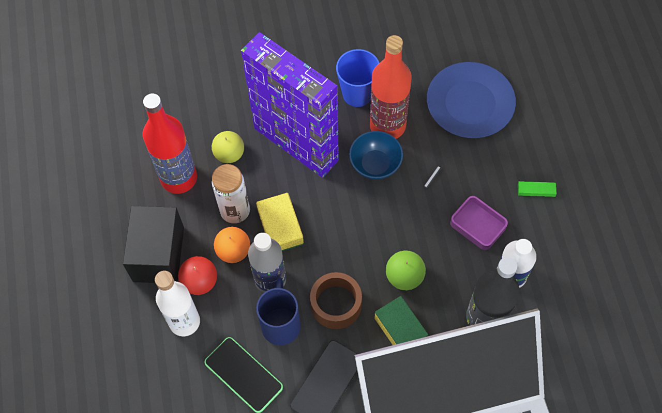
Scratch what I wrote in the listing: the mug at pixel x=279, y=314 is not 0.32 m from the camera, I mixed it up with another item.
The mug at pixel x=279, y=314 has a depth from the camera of 1.84 m.
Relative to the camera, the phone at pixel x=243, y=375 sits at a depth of 1.79 m.
